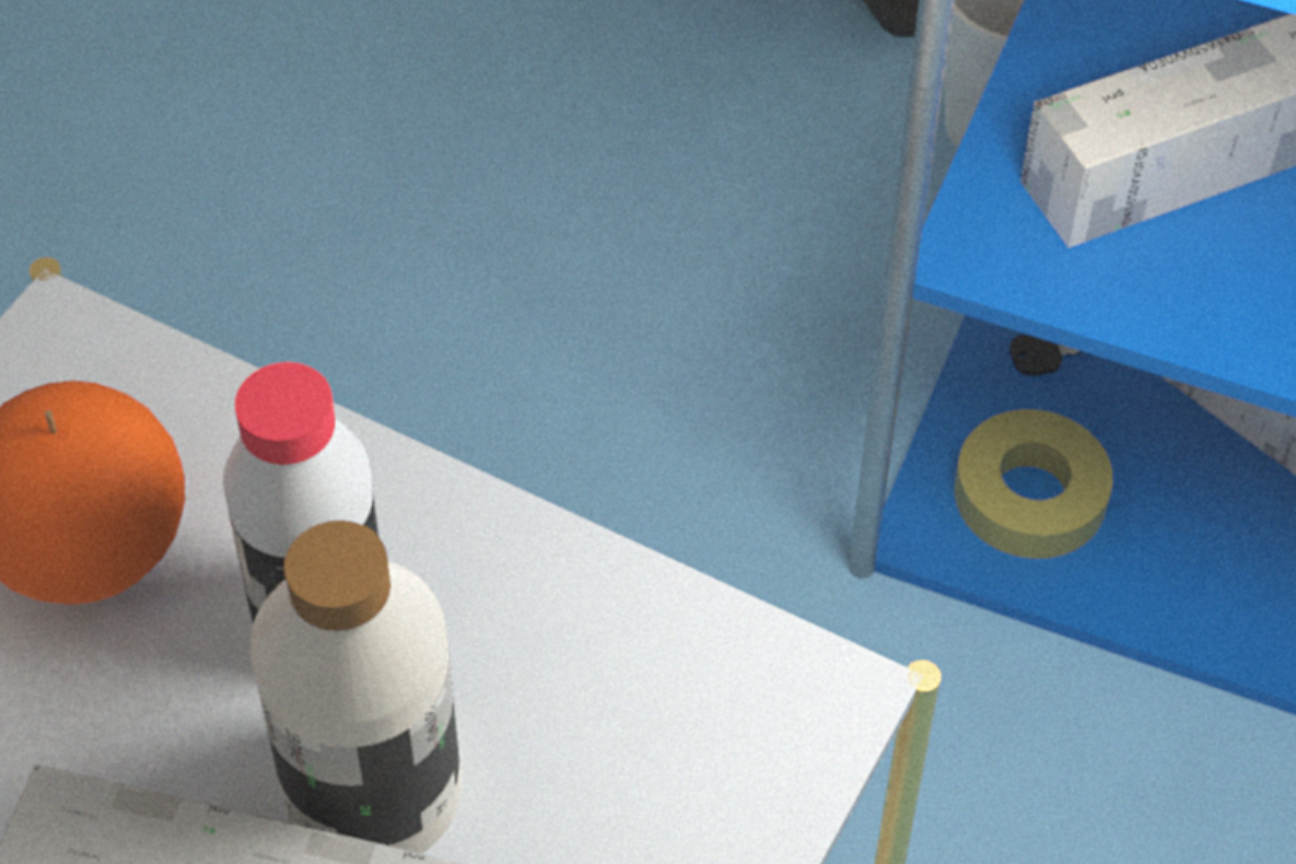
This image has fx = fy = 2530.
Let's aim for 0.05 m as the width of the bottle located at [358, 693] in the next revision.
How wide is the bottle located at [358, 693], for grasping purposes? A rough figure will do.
about 0.06 m

